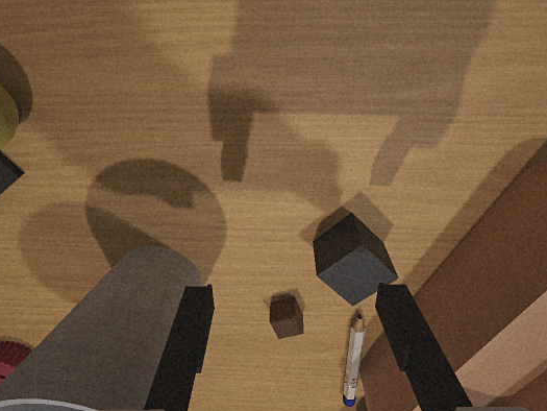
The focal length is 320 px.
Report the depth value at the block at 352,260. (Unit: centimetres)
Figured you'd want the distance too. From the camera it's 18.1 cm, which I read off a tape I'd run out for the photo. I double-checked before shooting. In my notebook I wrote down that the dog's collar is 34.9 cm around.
18.1 cm

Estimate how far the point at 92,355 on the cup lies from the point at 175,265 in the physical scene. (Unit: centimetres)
7.8 cm

